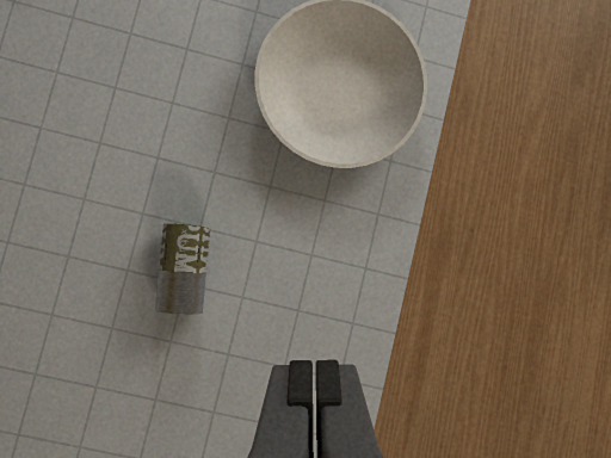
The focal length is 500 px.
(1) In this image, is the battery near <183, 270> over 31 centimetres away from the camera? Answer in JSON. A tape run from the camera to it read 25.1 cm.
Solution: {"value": false}
